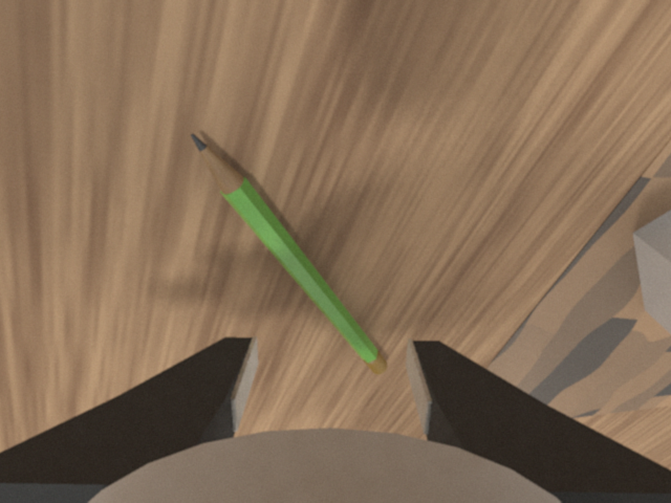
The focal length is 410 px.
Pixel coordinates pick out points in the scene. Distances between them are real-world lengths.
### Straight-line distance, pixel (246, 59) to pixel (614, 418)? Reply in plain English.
Straight line: 35.9cm.

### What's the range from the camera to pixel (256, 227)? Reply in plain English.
It's roughly 10.5cm from the lens.

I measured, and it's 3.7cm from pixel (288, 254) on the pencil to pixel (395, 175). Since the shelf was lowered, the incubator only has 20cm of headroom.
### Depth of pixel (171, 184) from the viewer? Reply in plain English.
The camera is 9.9cm from pixel (171, 184).

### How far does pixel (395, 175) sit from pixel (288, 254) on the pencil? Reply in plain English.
I get 3.7cm.

